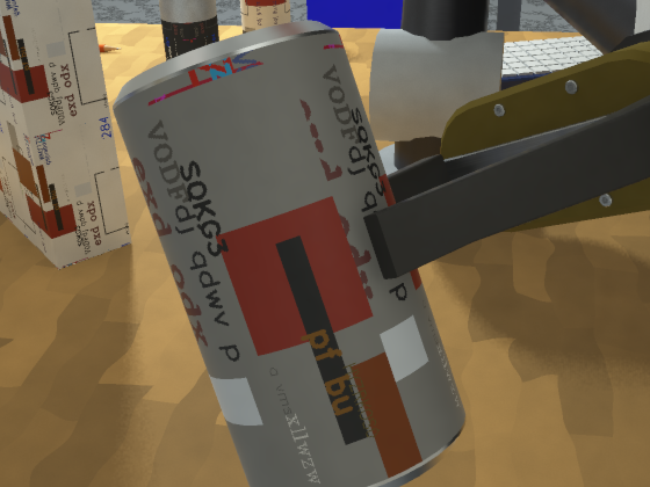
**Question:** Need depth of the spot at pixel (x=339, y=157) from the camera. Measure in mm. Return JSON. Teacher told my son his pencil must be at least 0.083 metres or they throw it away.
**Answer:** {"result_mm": 210}

